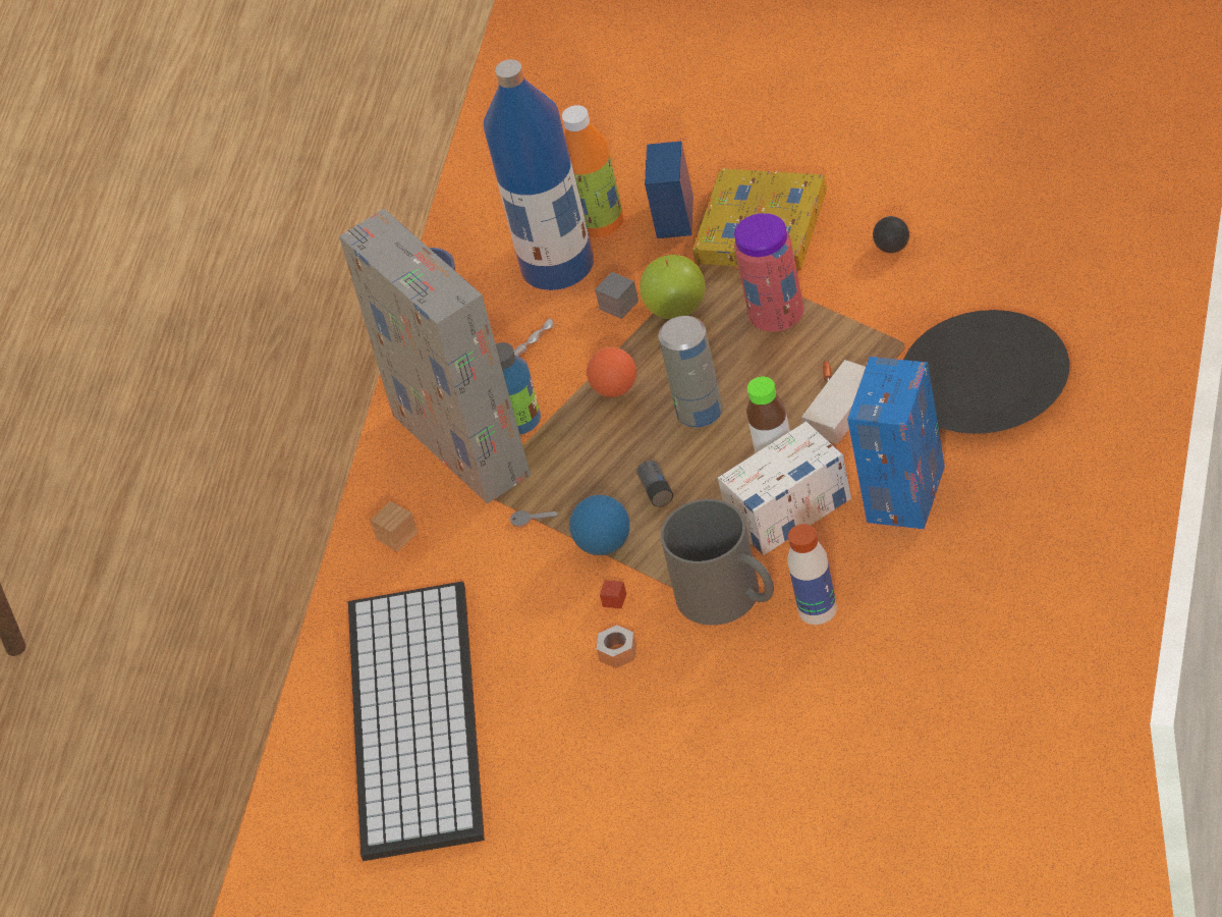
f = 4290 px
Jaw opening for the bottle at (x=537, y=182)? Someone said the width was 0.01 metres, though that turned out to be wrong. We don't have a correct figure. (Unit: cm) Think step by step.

Depth ≈ 490.9 cm
Endpoints: (498, 183), (571, 165)
Size in pixels = √((571 − 498)² + (183 − 165)²) = 75 px
Physical size = depth × size in pixels ÷ focal length = 490.9 × 75 ÷ 4290 = 8.6 cm
